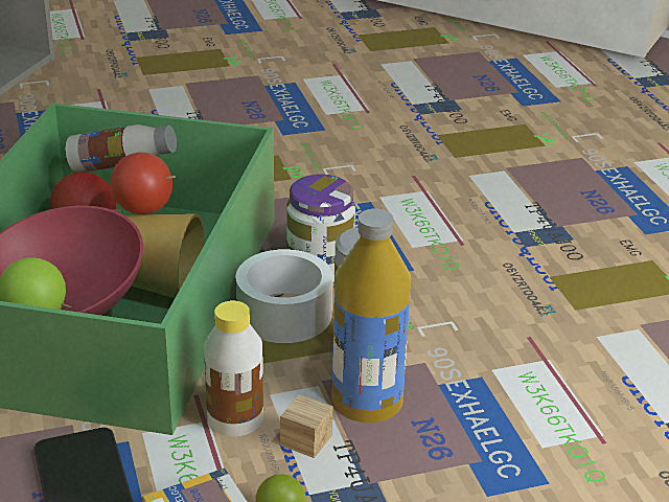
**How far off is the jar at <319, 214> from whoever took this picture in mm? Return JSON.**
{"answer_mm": 1244}

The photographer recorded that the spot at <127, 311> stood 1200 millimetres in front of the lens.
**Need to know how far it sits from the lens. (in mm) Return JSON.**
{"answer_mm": 1200}

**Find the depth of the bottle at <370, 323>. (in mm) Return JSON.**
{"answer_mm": 1012}

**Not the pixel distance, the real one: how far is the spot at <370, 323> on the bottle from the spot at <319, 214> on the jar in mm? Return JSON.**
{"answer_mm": 217}

